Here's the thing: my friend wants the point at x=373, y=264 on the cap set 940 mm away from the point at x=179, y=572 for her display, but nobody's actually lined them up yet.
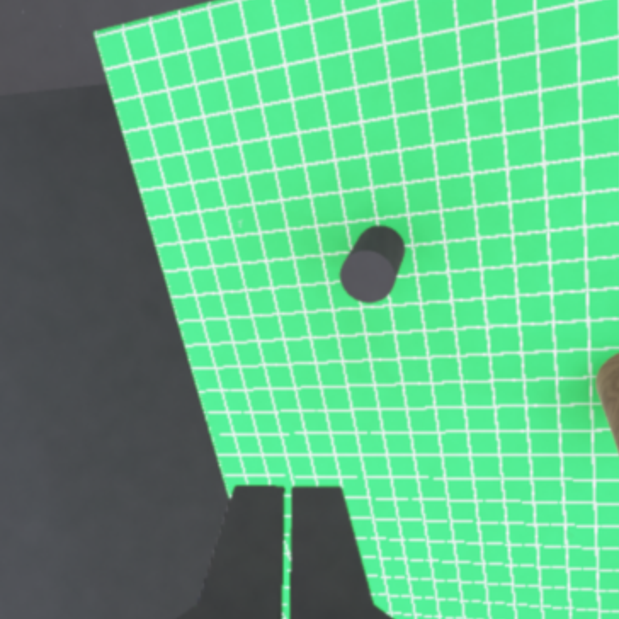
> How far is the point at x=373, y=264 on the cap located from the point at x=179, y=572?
785 mm
